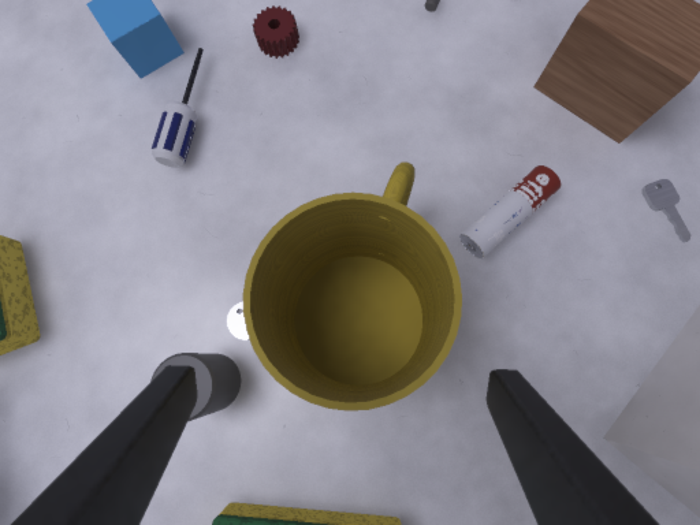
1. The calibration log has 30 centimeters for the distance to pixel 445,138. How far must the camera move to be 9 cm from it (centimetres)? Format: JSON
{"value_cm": 21}
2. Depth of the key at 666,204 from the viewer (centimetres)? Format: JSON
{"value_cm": 27.8}
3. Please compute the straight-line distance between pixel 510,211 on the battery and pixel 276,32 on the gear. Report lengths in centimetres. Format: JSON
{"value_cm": 20.9}
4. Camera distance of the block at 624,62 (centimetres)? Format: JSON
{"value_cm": 24.4}
